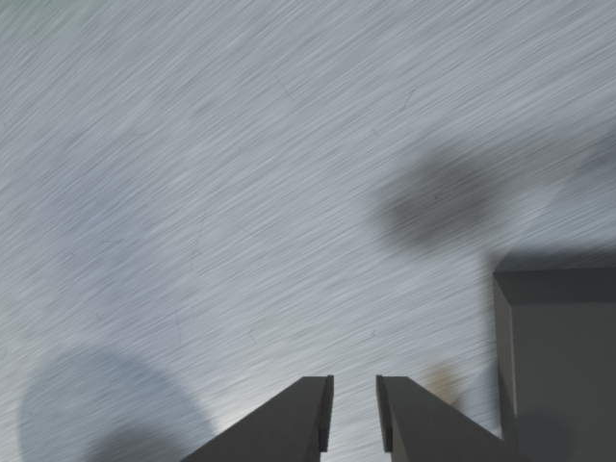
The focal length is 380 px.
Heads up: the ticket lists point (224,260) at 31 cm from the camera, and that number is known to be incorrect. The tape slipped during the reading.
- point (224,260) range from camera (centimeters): 24.8
